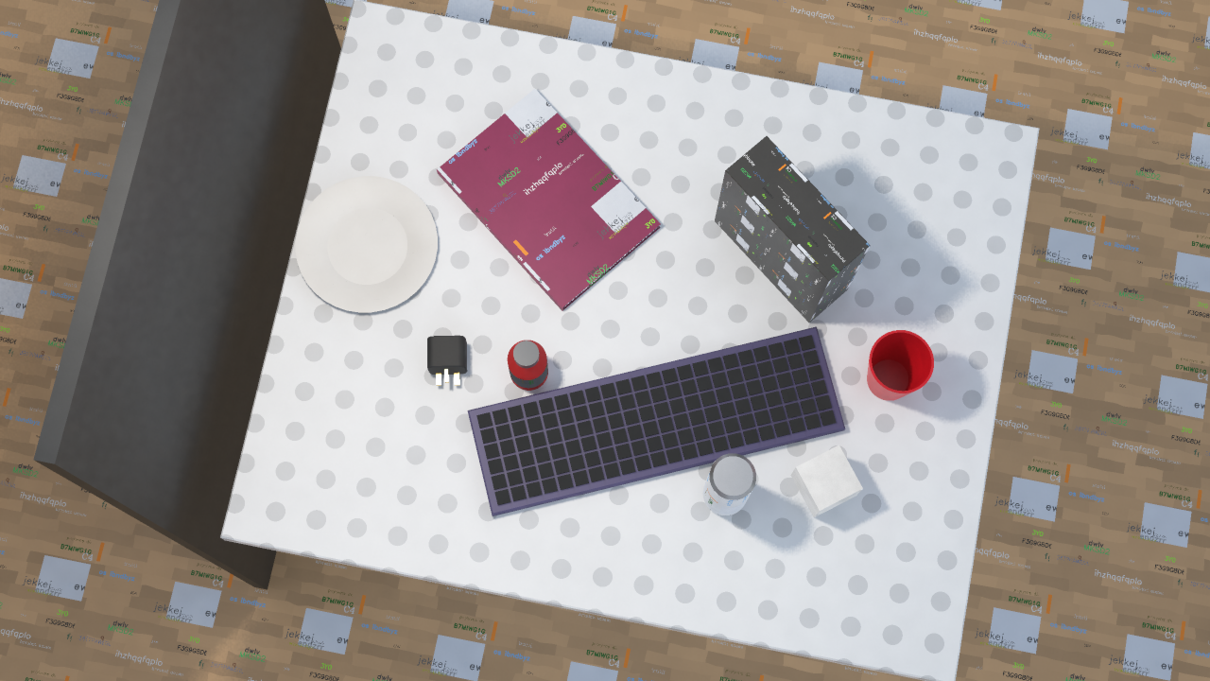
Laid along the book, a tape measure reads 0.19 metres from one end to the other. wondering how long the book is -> 0.19 metres.
